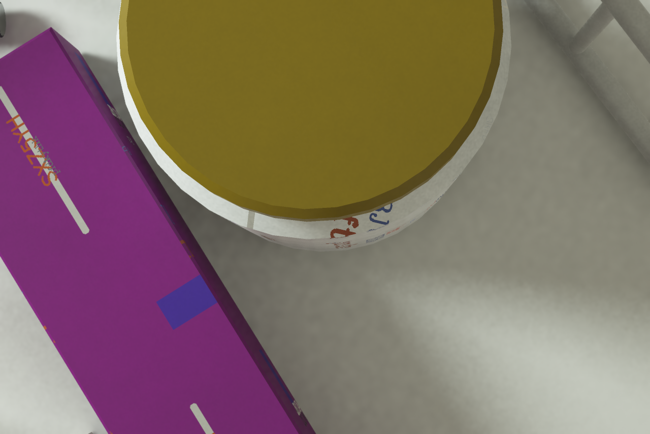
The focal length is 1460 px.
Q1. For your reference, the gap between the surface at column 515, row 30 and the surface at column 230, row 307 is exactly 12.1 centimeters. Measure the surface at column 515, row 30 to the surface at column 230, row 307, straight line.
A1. 12.1 centimeters

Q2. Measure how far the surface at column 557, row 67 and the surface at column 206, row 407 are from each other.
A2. 14.8 centimeters

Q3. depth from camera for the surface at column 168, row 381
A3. 39.6 centimeters

